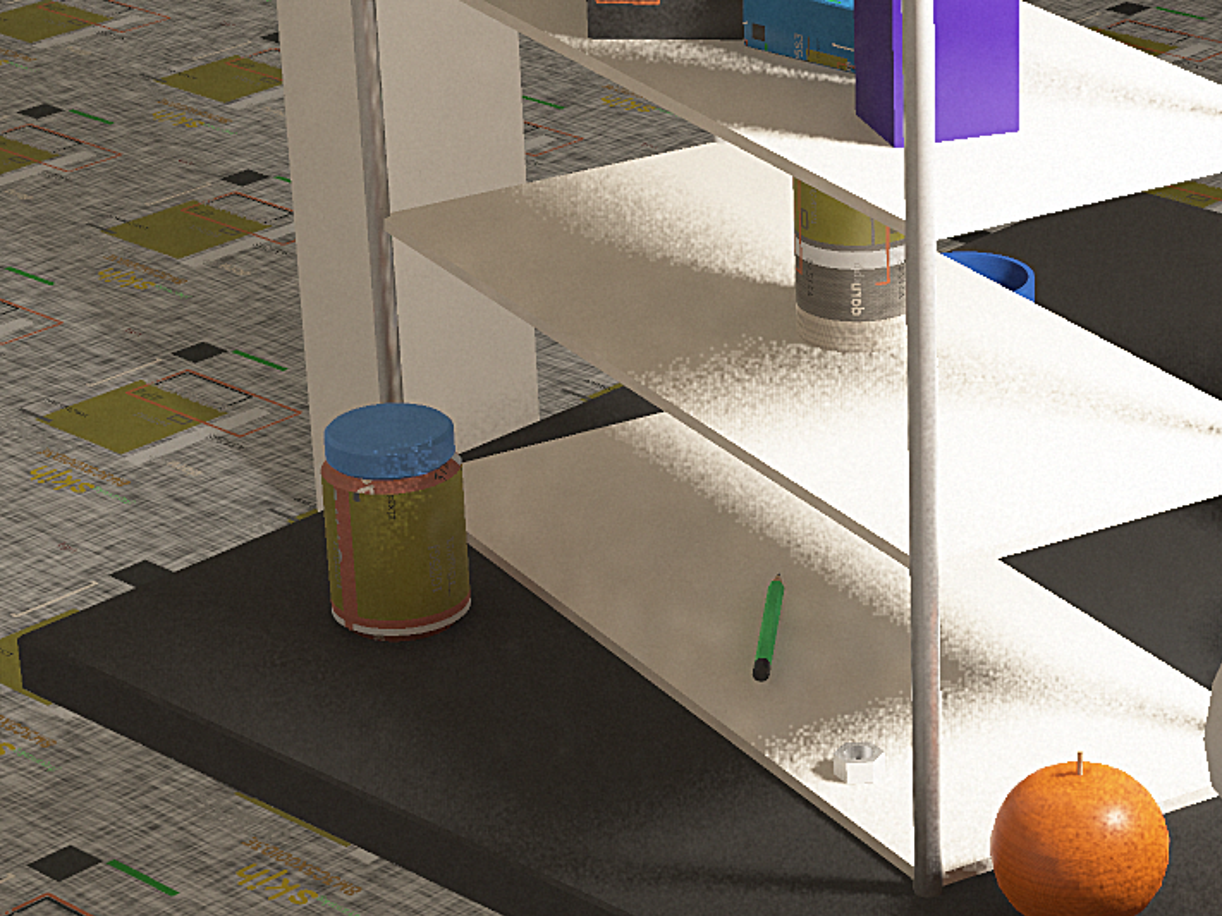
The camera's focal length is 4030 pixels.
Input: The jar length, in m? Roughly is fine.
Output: About 0.1 m
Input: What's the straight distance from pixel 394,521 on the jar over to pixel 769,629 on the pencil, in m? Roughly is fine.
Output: About 0.2 m
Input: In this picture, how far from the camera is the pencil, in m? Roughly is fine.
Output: About 1.8 m
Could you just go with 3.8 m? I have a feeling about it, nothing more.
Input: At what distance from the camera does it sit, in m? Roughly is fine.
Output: About 1.8 m
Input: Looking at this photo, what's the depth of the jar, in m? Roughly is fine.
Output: About 1.8 m
